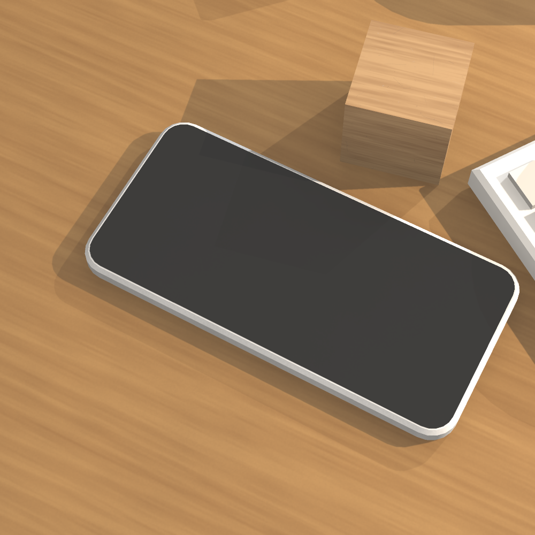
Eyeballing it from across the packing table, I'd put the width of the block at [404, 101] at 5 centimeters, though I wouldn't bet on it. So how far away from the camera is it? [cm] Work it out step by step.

Real size ≈ 4.0 cm
Edges: (350, 88), (456, 114)
Apparent size = sqrt((456 - 350)^2 + (114 - 88)^2) = 109 px
Focal length ≈ 1160 px
Distance from the camera = focal length * real size / apparent size = 1160 * 4.0 / 109 = 42.6 cm
